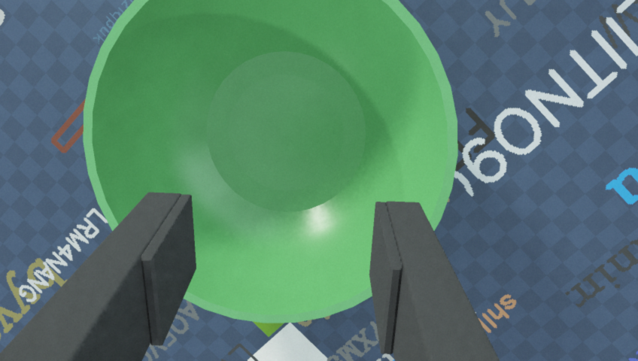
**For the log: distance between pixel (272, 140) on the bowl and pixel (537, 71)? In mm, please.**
103 millimetres

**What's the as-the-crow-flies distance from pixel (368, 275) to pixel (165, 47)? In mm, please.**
104 millimetres

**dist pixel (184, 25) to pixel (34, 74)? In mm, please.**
80 millimetres

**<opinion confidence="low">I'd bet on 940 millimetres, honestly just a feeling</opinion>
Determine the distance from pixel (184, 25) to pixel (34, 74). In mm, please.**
80 millimetres

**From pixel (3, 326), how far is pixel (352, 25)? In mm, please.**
206 millimetres

